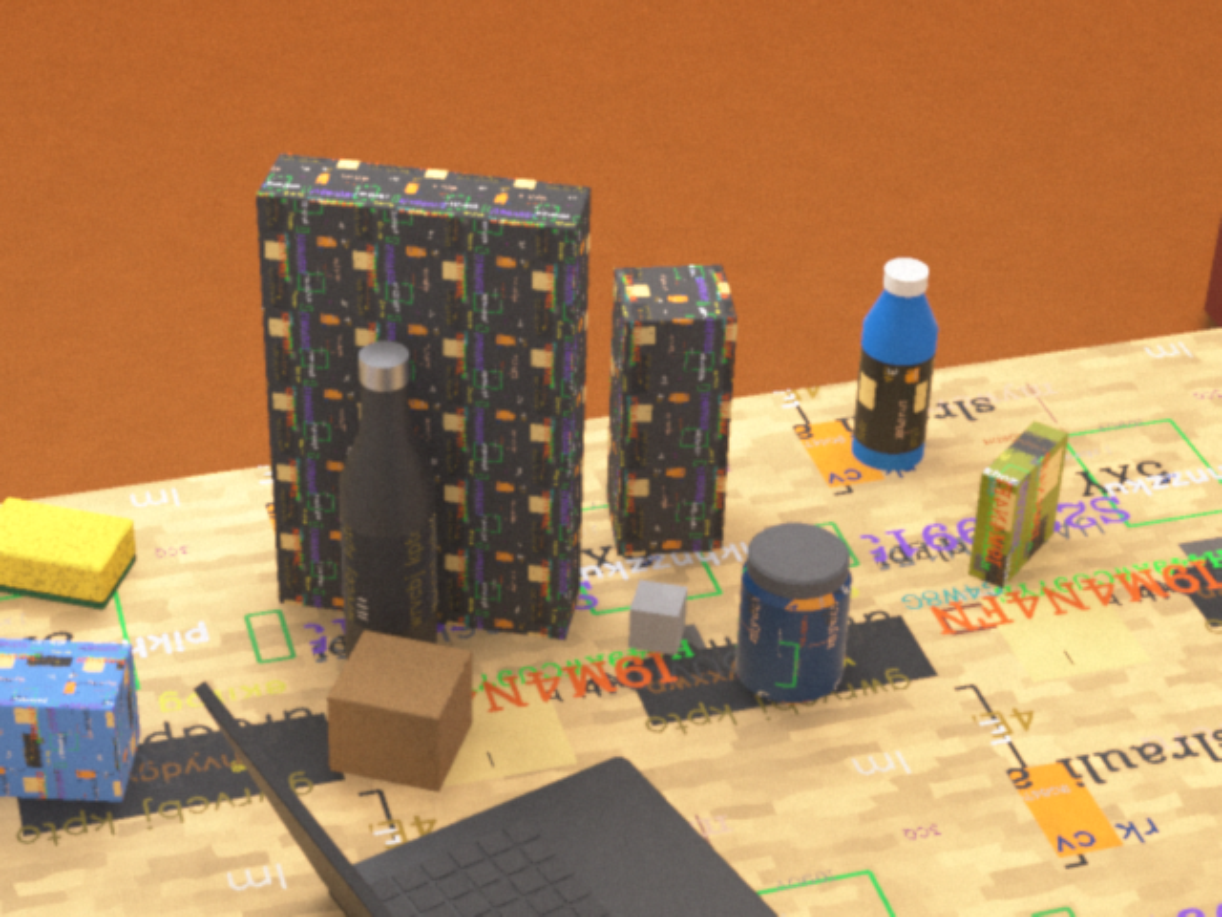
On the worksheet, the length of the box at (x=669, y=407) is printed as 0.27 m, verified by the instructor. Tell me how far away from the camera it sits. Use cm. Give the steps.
Actual size = 27.0 cm, as given
Opposite edges: (666, 552), (676, 266)
Apparent size = sqrt((676 - 666)^2 + (552 - 266)^2) = 286 px
Focal length: about 2650 px
Distance from the camera = focal length * actual size / apparent size = 2650 * 27.0 / 286 = 250.2 cm
